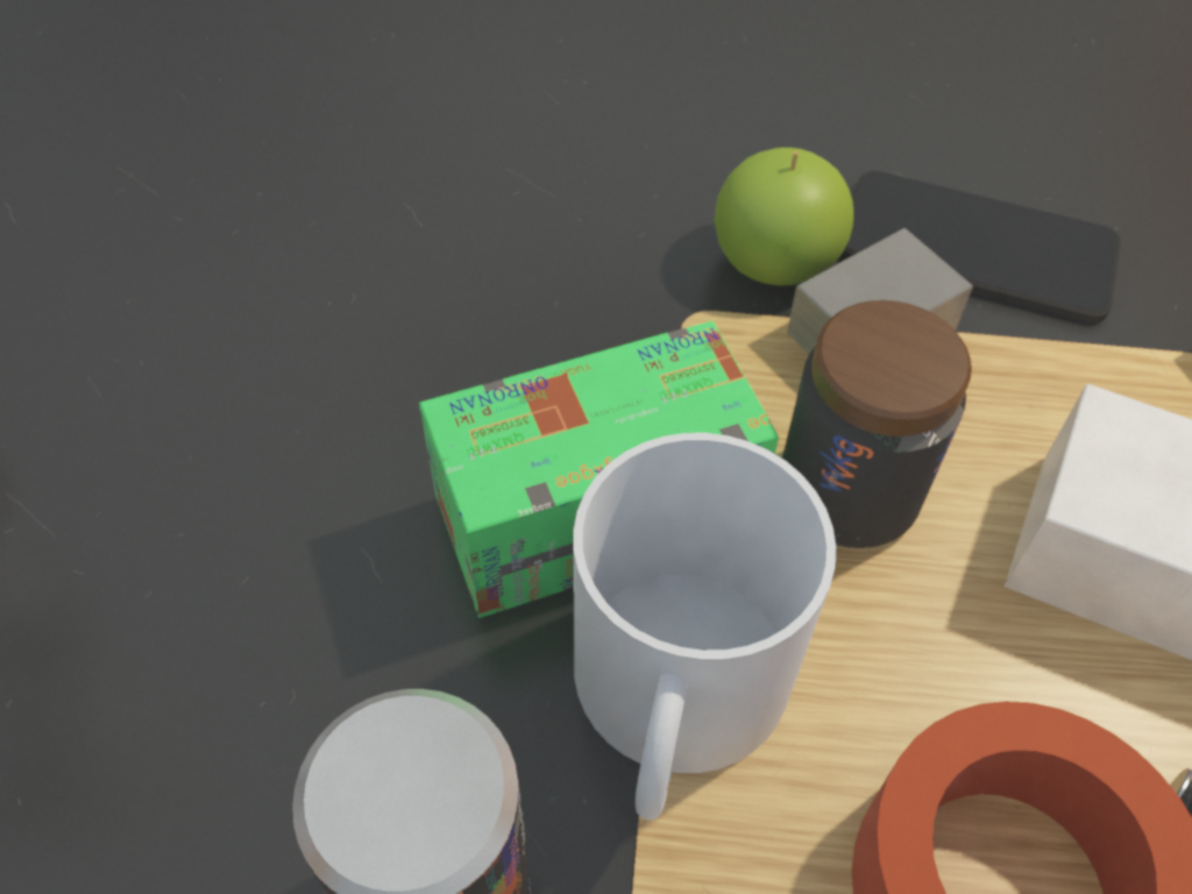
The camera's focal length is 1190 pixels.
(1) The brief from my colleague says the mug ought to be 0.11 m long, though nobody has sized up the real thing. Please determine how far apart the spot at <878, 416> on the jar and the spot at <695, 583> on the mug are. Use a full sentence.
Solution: The Euclidean distance from the spot at <878, 416> on the jar to the spot at <695, 583> on the mug measures 0.116 m.
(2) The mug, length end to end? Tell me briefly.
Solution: The longest visible dimension of the mug is 0.136 m.
